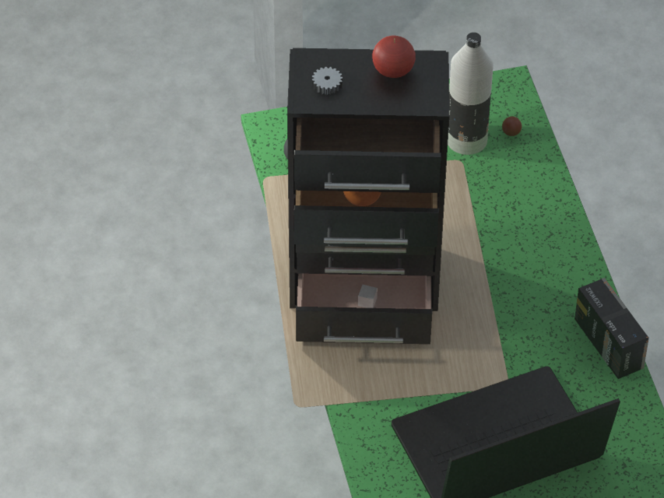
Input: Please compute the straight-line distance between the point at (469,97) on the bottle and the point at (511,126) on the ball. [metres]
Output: ~0.18 metres
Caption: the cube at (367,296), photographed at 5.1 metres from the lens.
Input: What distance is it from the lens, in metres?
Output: The answer is 5.1 metres.
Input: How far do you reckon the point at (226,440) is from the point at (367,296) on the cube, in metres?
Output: 1.08 metres
